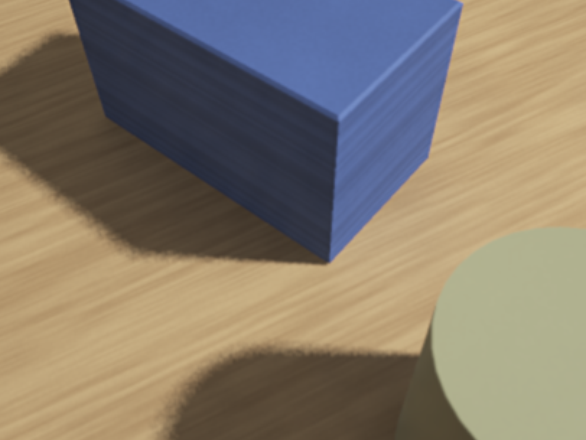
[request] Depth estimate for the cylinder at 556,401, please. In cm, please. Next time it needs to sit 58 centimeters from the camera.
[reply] 8.2 centimeters.
